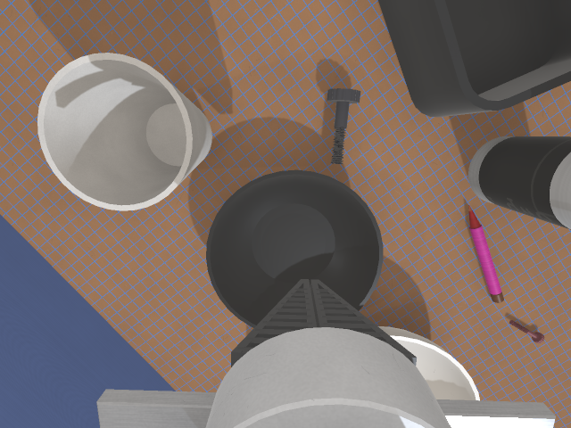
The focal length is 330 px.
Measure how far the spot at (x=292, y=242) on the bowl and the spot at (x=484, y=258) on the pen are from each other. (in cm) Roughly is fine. 16 centimeters.
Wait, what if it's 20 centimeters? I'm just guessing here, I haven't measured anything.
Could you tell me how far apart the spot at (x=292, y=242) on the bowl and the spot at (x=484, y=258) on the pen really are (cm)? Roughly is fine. 16 centimeters.
